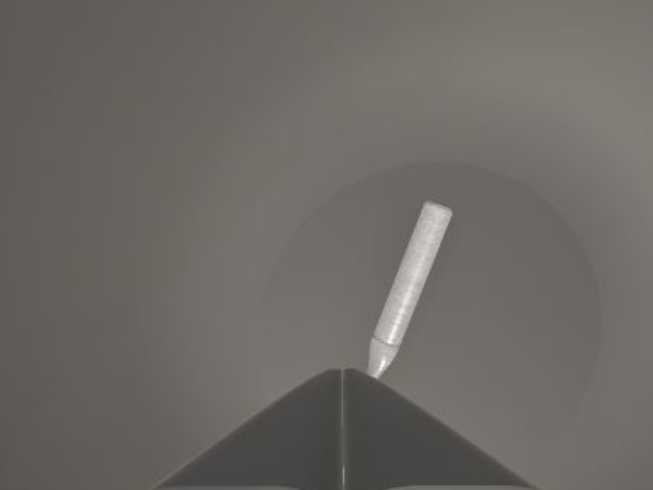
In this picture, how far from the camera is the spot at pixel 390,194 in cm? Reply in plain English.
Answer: The distance between the lens and the spot at pixel 390,194 is 13.7 cm.
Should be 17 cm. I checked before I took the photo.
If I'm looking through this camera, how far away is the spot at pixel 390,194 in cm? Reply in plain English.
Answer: The depth of the spot at pixel 390,194 is 17 cm.
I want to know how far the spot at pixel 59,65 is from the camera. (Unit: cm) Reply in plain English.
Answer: The spot at pixel 59,65 sits 12.5 cm from the camera.
